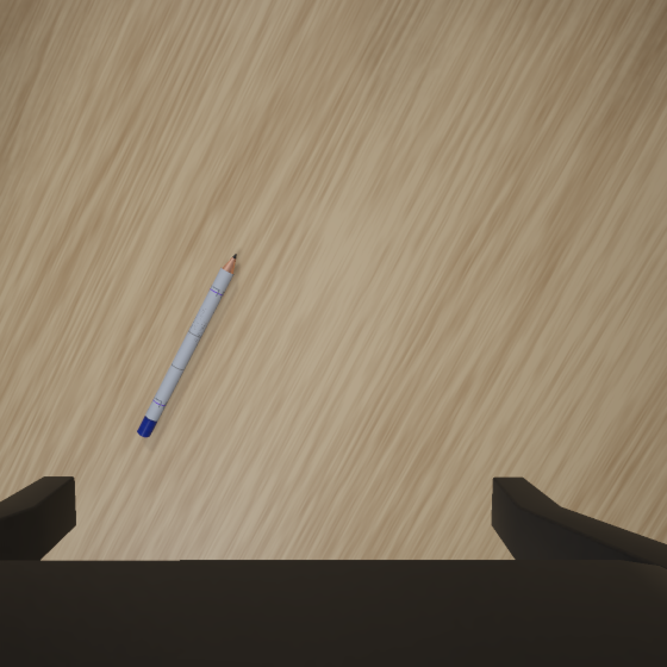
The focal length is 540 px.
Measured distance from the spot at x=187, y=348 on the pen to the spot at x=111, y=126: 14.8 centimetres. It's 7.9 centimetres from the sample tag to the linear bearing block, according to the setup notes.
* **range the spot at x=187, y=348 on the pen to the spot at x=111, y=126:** 14.8 centimetres
